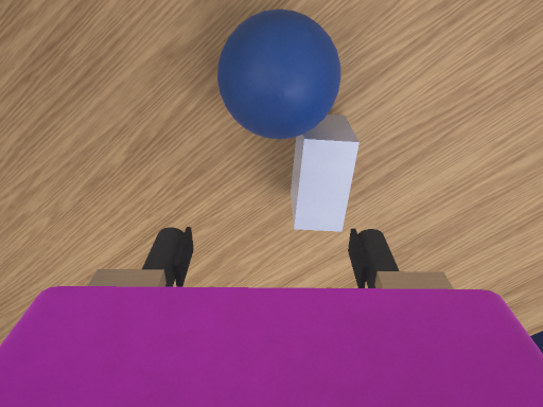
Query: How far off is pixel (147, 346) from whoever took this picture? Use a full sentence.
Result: The z-distance from the camera to pixel (147, 346) is 89 mm.
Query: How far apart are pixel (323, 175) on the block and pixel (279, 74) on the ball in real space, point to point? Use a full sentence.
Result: Pixel (323, 175) on the block and pixel (279, 74) on the ball are 69 mm apart.
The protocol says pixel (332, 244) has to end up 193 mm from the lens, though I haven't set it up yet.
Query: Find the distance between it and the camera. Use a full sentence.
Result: The depth of pixel (332, 244) is 310 mm.
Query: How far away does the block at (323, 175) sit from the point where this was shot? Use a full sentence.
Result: The block at (323, 175) sits 225 mm from the camera.
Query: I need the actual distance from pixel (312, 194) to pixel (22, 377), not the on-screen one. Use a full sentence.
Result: The direct distance between pixel (312, 194) and pixel (22, 377) works out to 174 mm.
